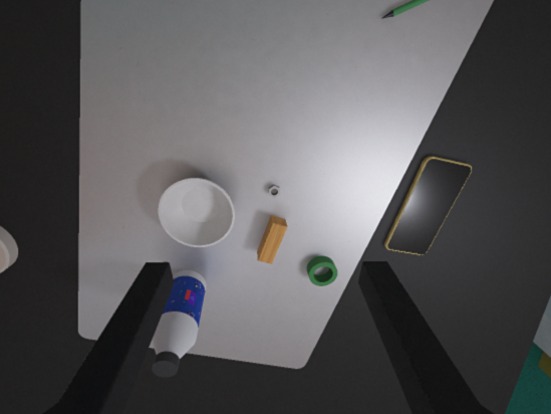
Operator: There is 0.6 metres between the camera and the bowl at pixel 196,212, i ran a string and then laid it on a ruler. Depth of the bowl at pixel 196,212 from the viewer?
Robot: The depth is 0.6 metres.
